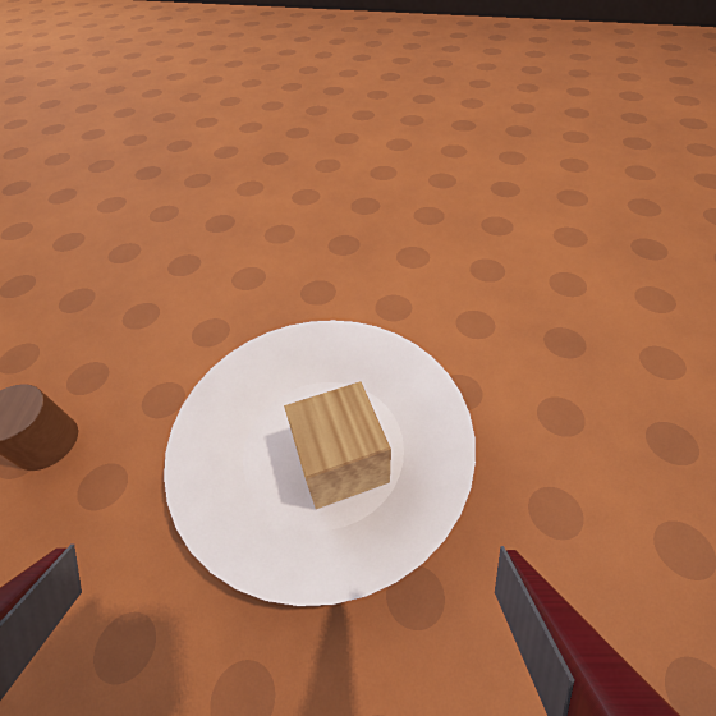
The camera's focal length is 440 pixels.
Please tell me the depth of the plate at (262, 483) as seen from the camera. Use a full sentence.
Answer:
The camera is separated from the plate at (262, 483) by 21.3 centimetres.
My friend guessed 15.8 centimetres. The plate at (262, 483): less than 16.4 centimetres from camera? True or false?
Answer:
False
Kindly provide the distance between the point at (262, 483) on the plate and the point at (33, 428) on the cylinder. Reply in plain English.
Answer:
Straight-line distance, the point at (262, 483) on the plate to the point at (33, 428) on the cylinder: 11.3 centimetres.
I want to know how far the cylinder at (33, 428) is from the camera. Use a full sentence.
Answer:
Relative to the camera, the cylinder at (33, 428) sits at a depth of 20.9 centimetres.
